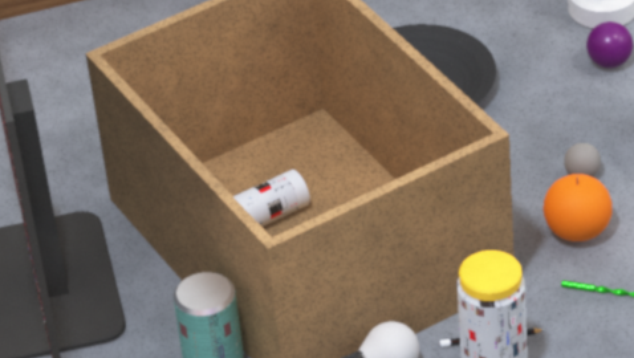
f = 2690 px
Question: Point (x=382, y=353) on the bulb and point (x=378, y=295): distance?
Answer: 0.06 m

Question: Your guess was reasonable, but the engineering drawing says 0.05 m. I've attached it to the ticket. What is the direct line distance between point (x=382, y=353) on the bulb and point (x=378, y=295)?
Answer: 0.05 m

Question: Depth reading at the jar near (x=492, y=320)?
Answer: 2.2 m

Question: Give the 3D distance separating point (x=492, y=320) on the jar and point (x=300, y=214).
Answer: 0.3 m

